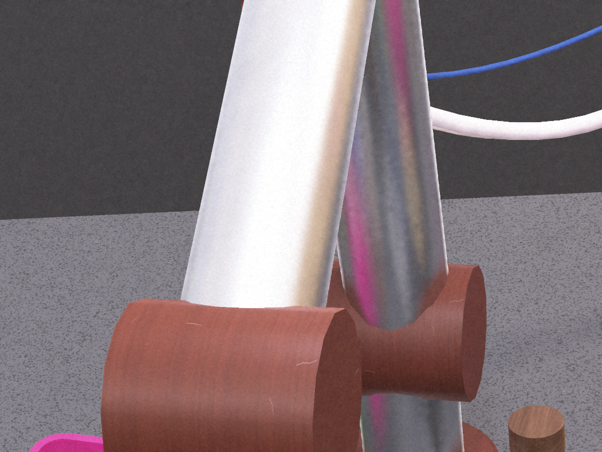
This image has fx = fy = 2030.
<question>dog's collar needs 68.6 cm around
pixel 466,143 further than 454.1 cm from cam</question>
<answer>No.</answer>
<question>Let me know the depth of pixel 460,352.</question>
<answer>Approx. 128.1 cm.</answer>
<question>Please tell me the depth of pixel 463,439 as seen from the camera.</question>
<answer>Approx. 140.3 cm.</answer>
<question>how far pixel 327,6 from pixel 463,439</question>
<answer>Approx. 47.2 cm.</answer>
